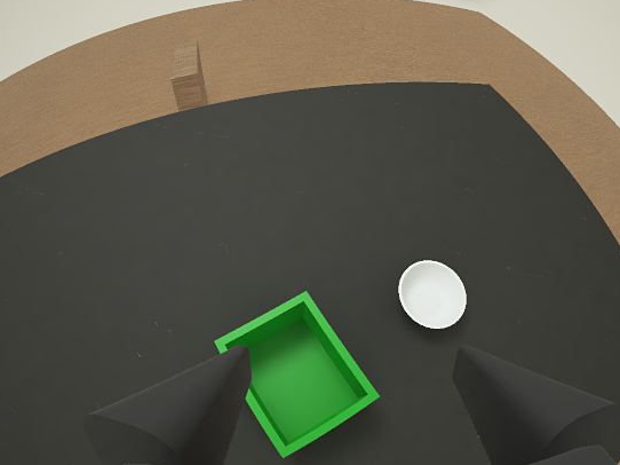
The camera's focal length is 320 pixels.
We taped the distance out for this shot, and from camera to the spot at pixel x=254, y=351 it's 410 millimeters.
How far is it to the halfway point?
205 millimeters
